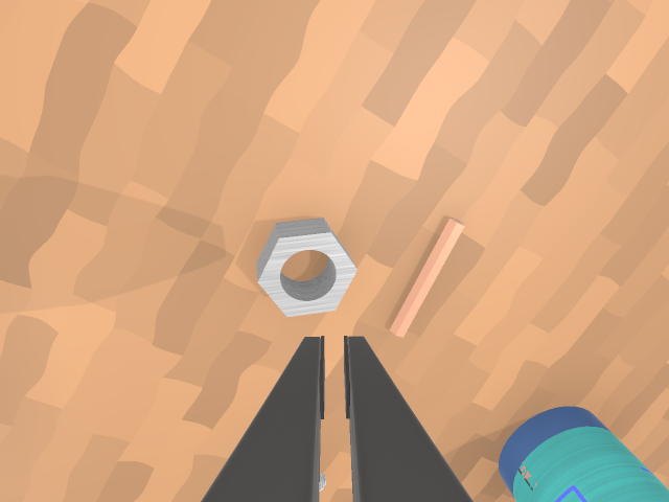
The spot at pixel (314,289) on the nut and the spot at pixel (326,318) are 2 cm apart.
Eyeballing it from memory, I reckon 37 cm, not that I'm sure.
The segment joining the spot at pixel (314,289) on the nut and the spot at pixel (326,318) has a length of 2 cm.
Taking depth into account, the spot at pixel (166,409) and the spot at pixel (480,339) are 14 cm apart.
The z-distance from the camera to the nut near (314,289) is 18 cm.
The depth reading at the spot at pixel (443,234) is 19 cm.
